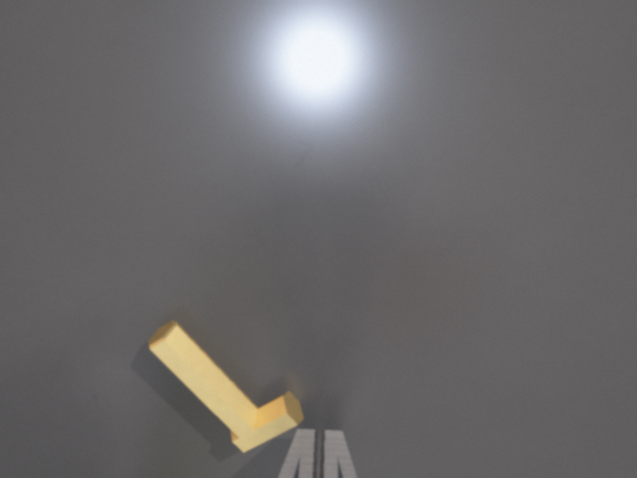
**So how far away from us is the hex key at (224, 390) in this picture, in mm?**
Approximately 115 mm.

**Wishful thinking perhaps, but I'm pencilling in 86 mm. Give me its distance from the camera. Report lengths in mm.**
Approximately 115 mm.

